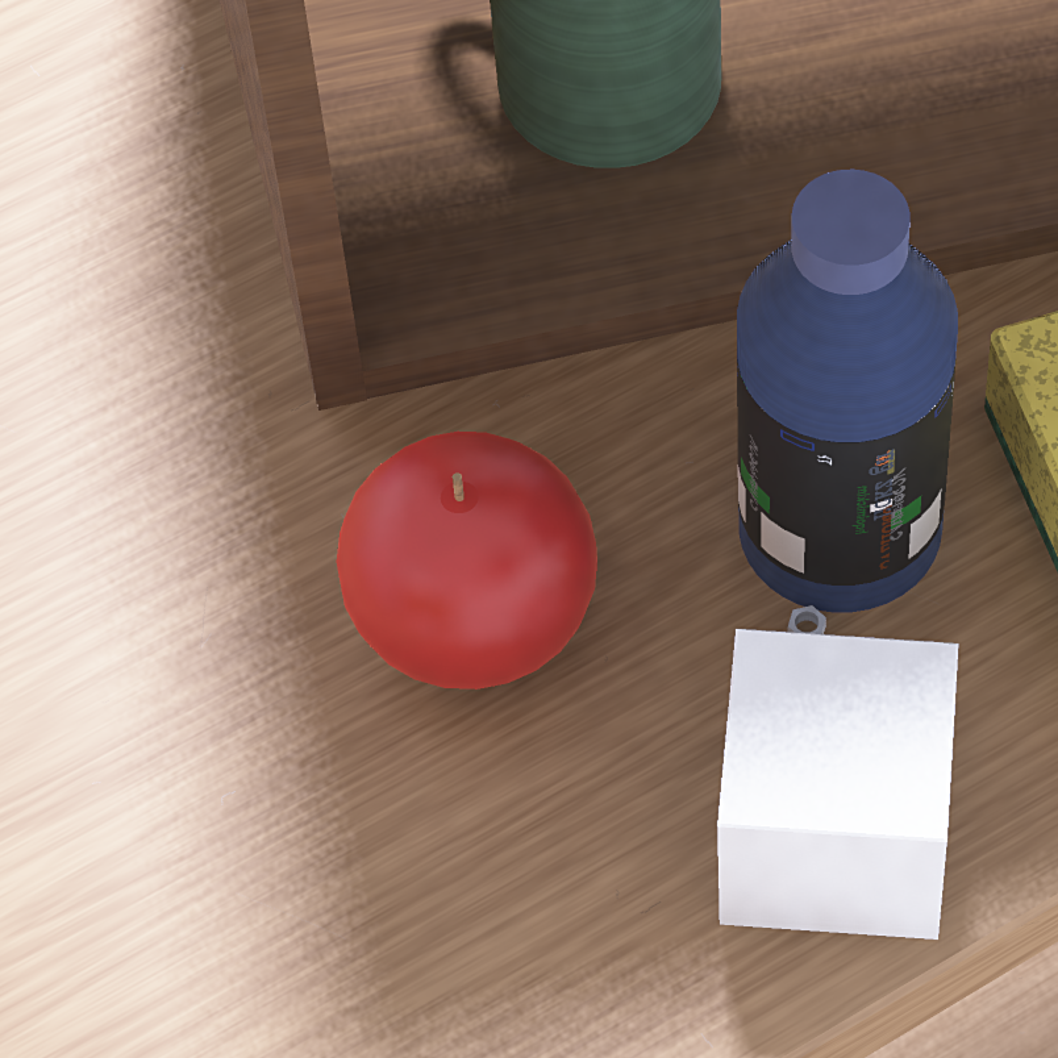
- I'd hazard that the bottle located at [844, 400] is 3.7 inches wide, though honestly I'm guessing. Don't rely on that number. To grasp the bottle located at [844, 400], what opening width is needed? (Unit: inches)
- 2.3 inches
